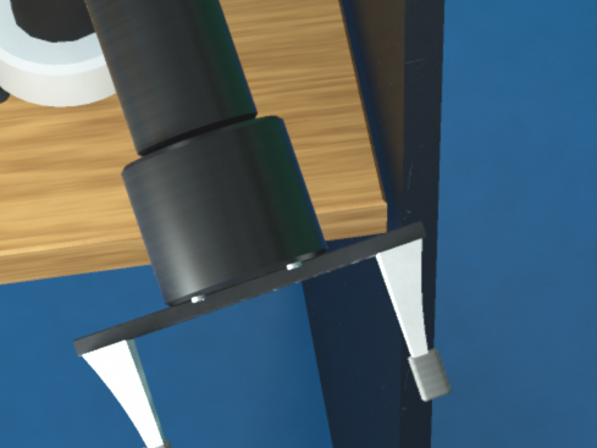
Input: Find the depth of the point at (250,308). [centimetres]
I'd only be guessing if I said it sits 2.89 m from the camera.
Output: 214.2
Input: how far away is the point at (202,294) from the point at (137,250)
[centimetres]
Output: 51.4
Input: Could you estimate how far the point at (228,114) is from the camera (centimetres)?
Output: 80.4
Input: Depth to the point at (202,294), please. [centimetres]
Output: 79.7
